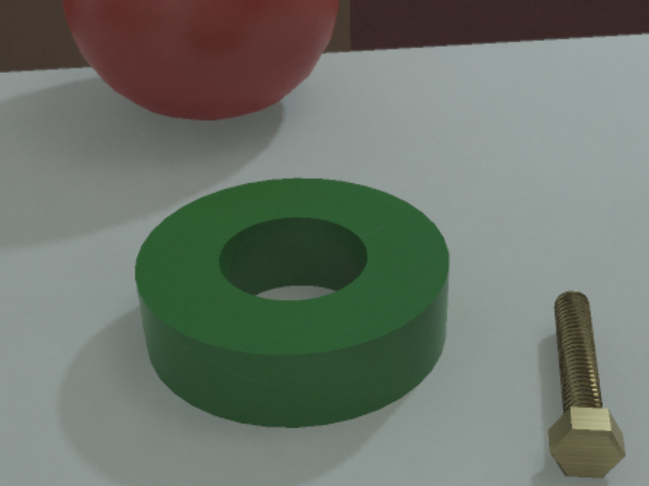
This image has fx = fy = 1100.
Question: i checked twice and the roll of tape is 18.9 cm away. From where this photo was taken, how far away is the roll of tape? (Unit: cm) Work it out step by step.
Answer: Depth = 18.9 cm (from the question)
So the depth is 18.9 cm.
